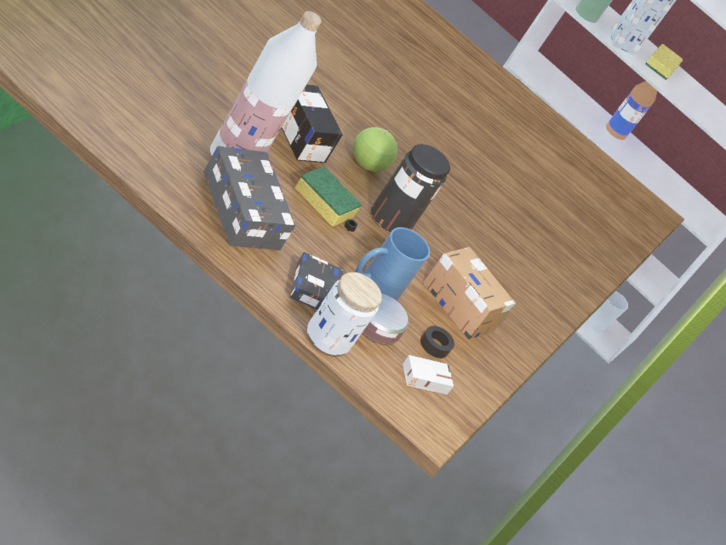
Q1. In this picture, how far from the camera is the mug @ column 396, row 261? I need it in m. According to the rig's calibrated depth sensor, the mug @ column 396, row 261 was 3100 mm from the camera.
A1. 3.1 m

